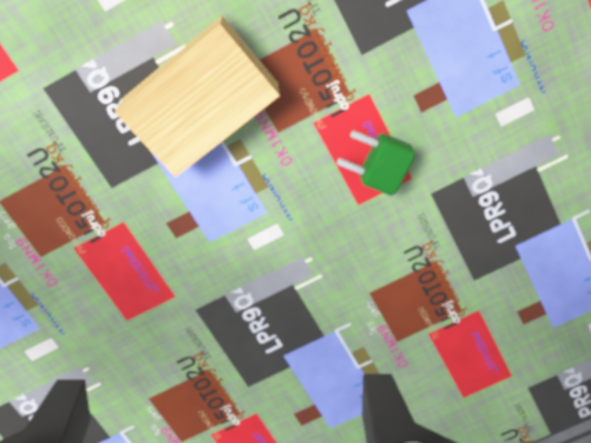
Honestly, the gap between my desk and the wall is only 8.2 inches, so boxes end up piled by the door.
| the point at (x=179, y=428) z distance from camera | 21.3 inches. |
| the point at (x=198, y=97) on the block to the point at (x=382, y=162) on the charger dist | 4.5 inches. |
